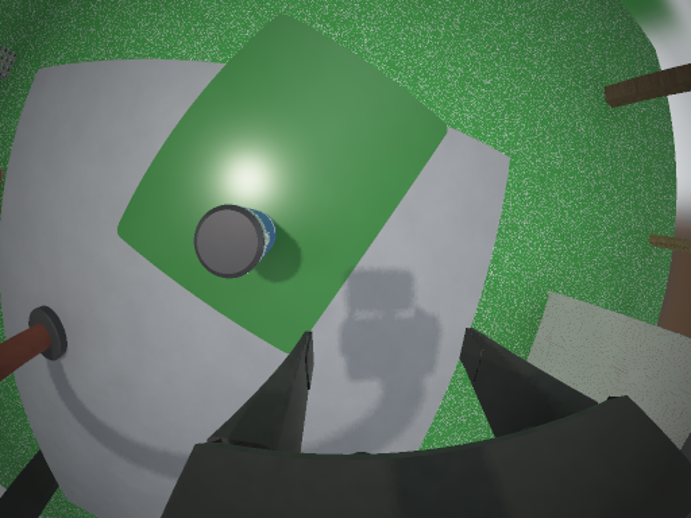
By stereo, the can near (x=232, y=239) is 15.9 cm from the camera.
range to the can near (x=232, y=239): 15.9 cm
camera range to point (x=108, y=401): 26 cm
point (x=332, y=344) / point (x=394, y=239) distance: 13.4 cm
